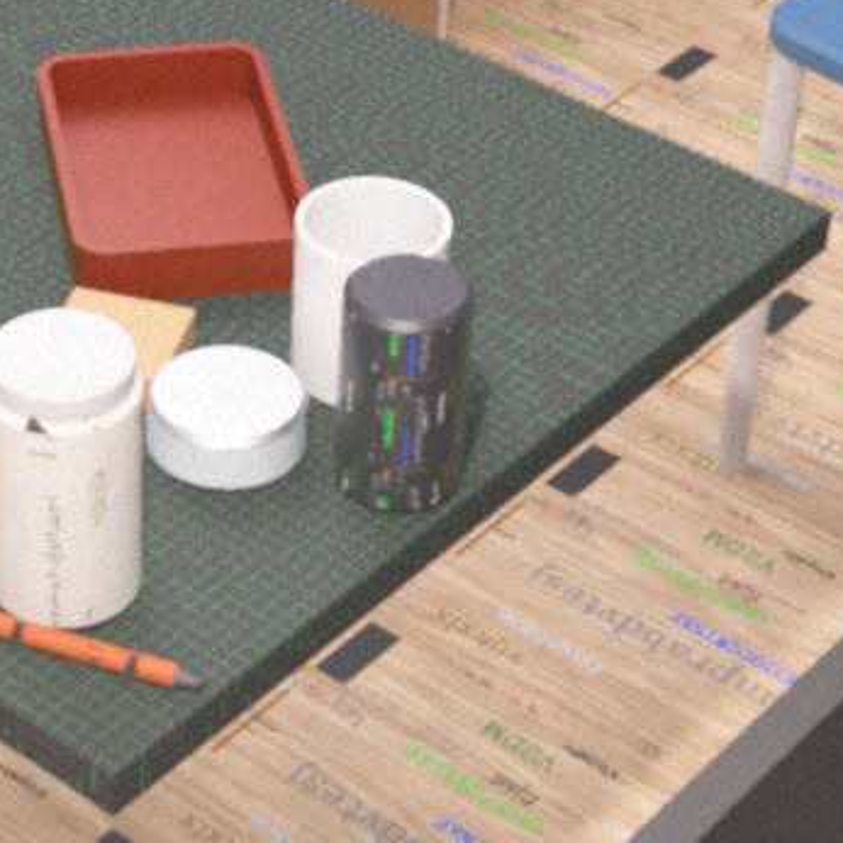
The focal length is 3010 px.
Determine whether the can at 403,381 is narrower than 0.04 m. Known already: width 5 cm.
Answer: nope
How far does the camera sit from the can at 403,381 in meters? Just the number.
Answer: 1.18
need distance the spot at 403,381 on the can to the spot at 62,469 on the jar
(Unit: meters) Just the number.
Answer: 0.15
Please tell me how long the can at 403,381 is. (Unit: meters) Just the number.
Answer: 0.1
